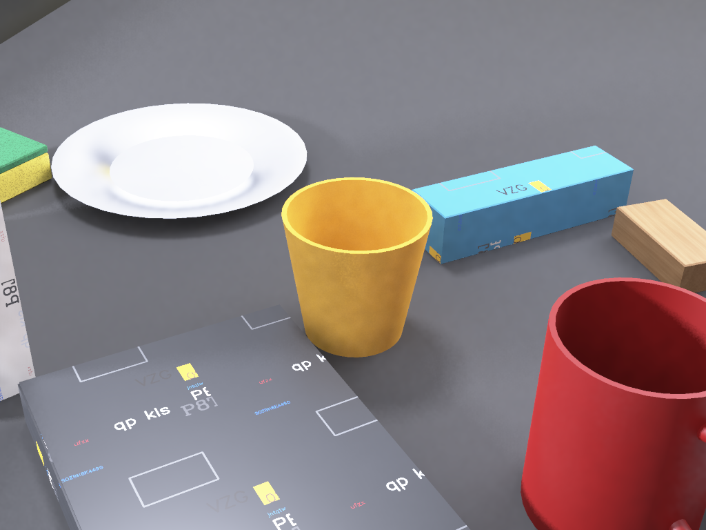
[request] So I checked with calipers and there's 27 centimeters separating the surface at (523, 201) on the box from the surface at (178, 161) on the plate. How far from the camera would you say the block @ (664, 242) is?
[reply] 62.4 centimeters
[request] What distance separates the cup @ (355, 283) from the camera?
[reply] 51.6 centimeters
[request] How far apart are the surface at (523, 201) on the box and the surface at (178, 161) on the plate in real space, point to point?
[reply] 27 centimeters
